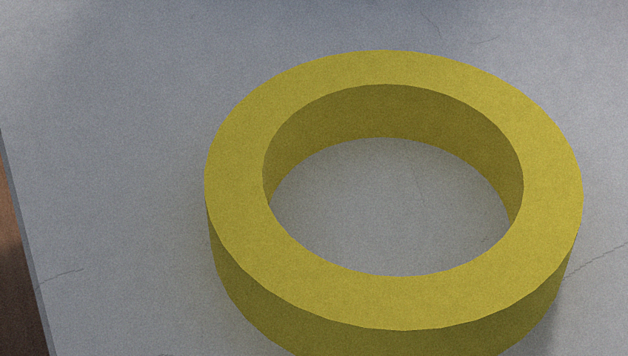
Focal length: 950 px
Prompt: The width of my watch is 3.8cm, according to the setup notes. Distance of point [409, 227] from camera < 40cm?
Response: Yep.

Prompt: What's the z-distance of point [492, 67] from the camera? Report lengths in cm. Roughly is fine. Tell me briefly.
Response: It's 34cm away.

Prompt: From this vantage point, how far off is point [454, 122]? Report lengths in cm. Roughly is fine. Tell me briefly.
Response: Roughly 31cm from the viewpoint.

